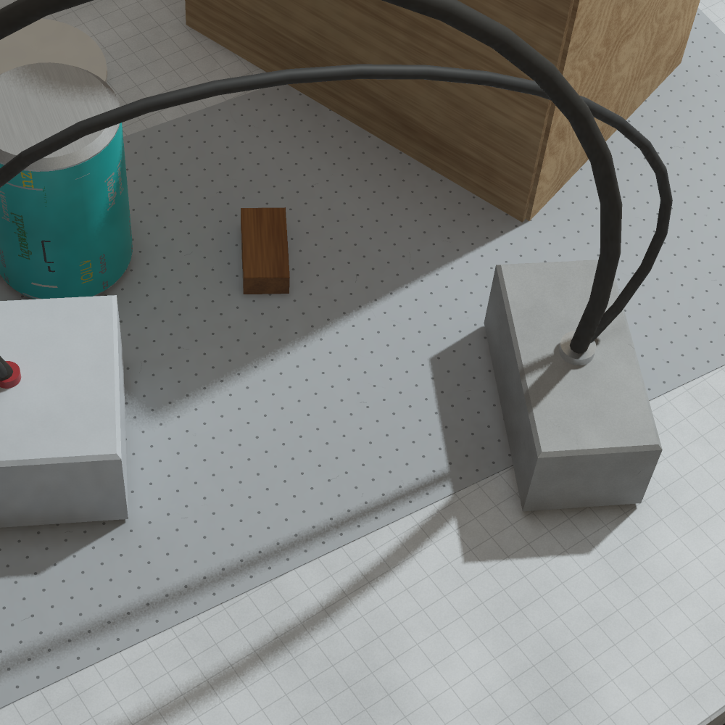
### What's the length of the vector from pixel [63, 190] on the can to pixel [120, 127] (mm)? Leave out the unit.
43

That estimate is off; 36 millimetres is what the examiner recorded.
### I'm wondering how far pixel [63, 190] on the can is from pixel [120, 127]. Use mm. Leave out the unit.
36

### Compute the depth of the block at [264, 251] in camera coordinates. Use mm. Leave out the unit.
694

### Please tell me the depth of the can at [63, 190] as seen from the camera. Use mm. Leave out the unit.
623

